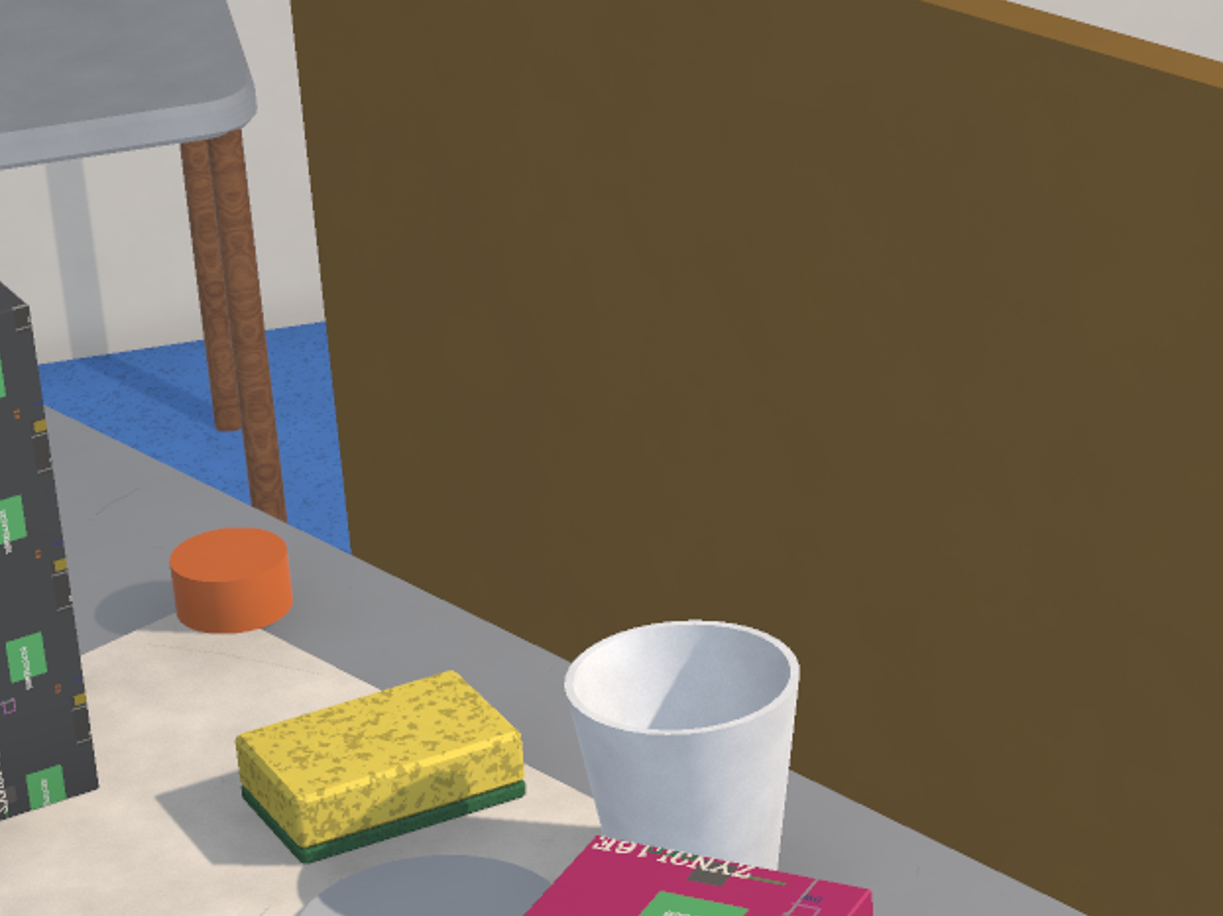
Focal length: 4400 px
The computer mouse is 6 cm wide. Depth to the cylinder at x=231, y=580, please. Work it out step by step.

True size: about 4.5 cm
Edges: (174, 587), (288, 573)
Size in pixels = sqrt((288 - 174)^2 + (587 - 573)^2) = 115 px
Depth = focal length * true size / size in pixels = 4400 * 4.5 / 115 = 172.2 cm
